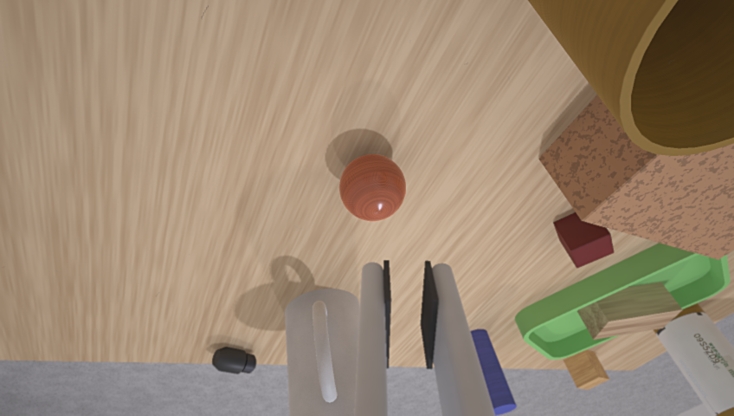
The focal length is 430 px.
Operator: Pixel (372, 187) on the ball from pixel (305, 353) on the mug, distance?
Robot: Approx. 0.158 metres
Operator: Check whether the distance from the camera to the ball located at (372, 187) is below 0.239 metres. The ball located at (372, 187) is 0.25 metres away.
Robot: Nope
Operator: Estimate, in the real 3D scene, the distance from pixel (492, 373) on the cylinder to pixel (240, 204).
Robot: Approx. 0.332 metres
